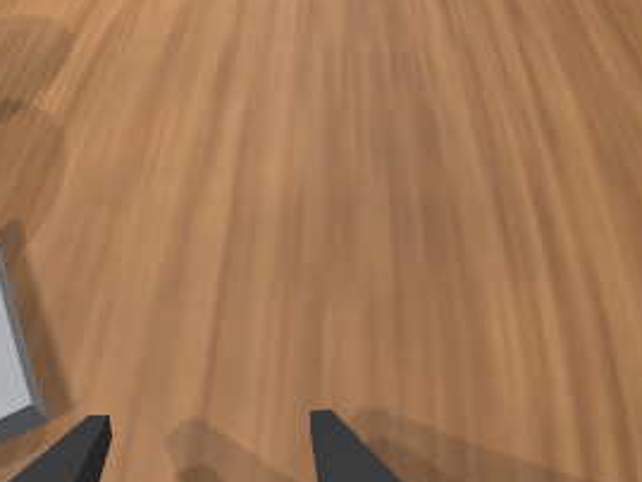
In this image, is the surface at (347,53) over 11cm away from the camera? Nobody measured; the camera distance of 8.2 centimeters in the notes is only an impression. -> Yes
